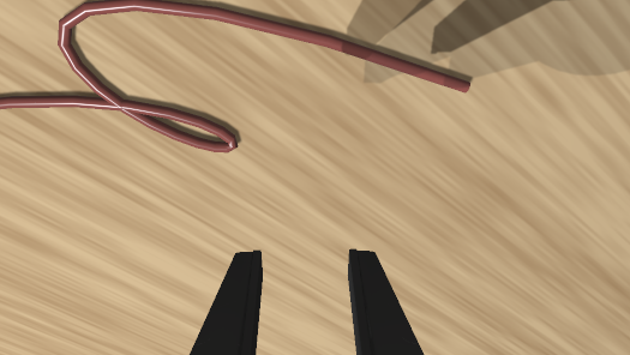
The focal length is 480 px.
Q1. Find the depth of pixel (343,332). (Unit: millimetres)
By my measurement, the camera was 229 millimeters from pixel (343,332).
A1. 229 millimeters

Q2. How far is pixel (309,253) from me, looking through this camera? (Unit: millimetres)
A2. 198 millimeters

